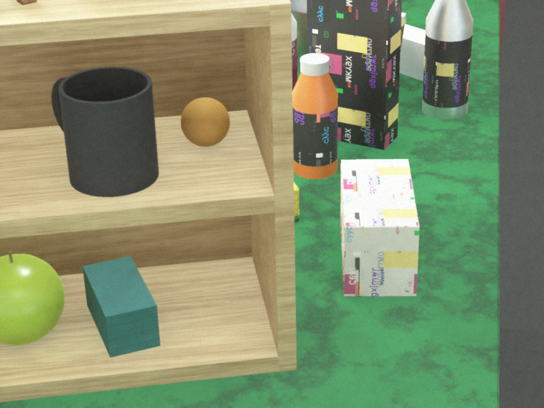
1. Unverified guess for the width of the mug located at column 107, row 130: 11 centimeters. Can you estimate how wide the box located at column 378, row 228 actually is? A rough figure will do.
Approximately 7 centimeters.
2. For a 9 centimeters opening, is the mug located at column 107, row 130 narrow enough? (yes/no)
yes
